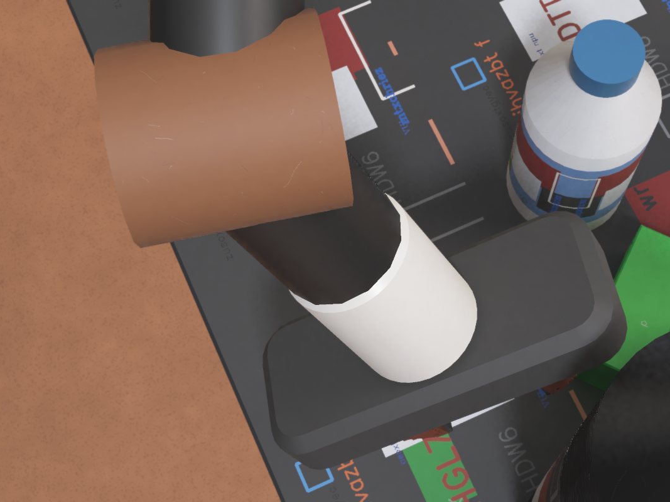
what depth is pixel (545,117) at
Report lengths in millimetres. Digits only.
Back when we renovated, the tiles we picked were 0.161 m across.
560
